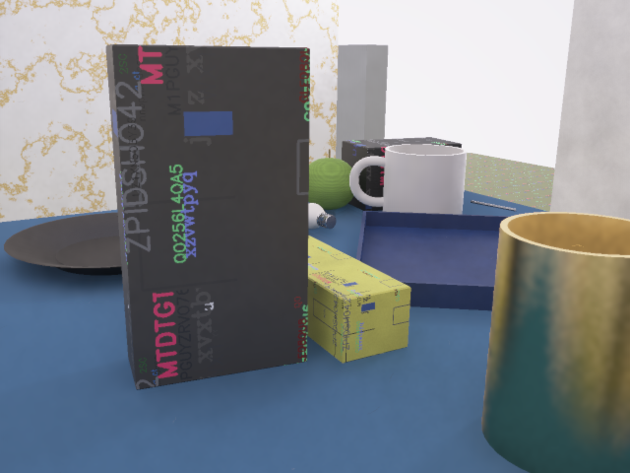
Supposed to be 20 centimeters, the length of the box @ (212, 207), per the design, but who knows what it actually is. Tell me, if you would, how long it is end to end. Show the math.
Depth ≈ 32.4 cm
Edge pixels: (207, 45), (207, 377)
Apparent size = 377 − 45 = 332 px
Focal length ≈ 640 px
Real size = depth × apparent size ÷ focal length = 32.4 × 332 ÷ 640 = 16.8 cm
